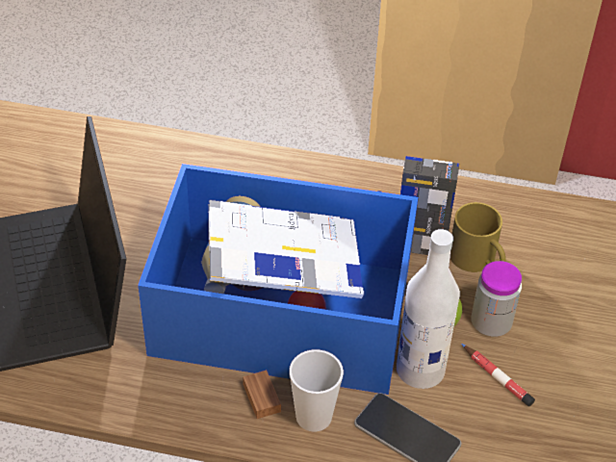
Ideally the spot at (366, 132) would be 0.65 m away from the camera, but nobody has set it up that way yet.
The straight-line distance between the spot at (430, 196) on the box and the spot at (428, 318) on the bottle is 0.28 m.
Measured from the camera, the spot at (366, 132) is 3.56 m away.
